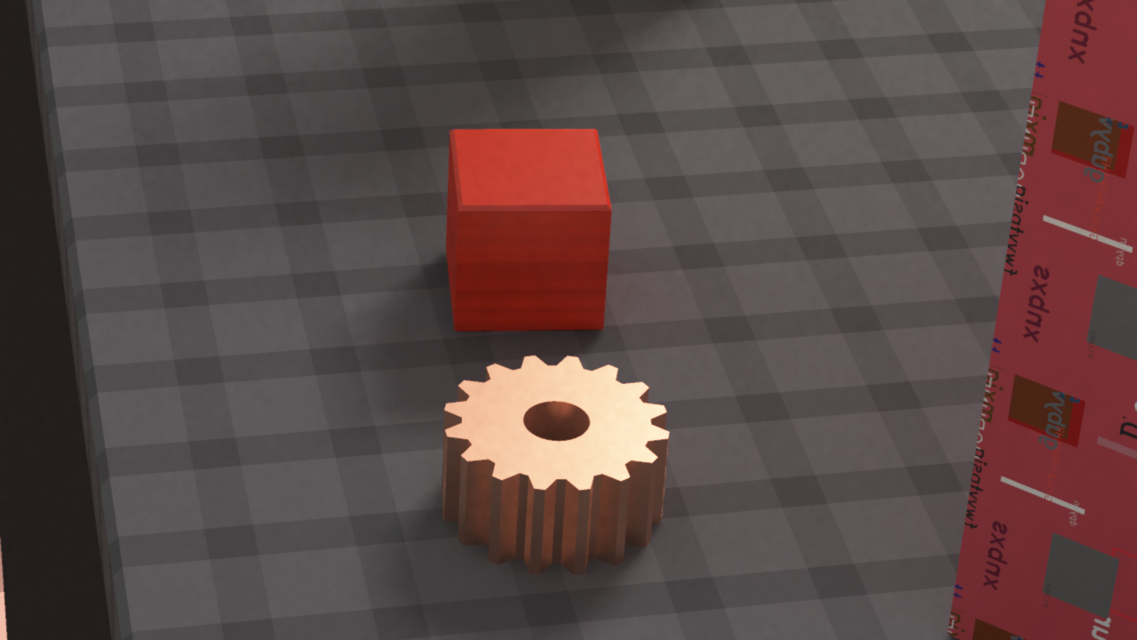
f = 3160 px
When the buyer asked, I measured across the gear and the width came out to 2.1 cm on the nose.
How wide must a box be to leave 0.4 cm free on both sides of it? That would be 2.9 cm.
